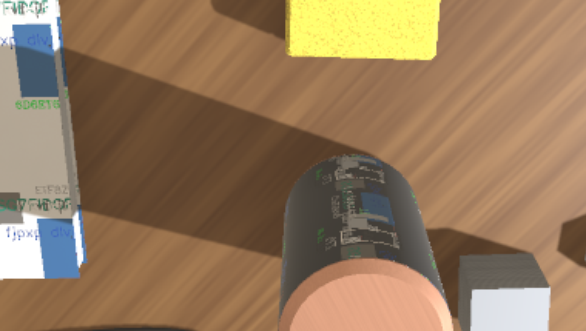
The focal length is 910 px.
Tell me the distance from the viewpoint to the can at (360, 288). Around 13 inches
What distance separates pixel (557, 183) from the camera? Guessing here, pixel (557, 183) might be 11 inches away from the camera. Around 18 inches
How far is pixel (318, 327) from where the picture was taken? Around 13 inches
